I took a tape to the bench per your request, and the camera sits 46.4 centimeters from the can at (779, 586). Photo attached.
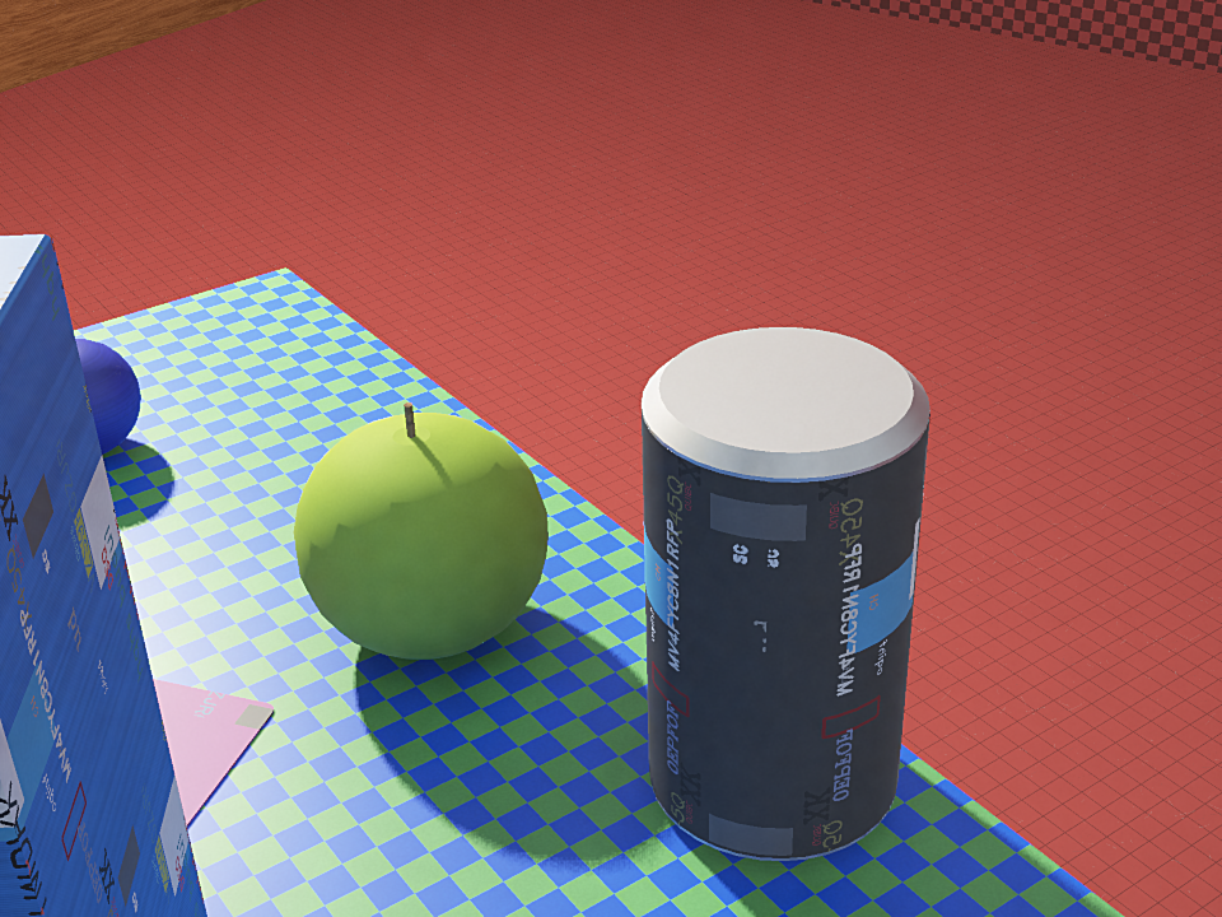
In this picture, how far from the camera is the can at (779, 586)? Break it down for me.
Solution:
Distance from the camera ≈ 46.4 cm (as stated)
There's nothing to calculate: the depth is 46.4 cm.
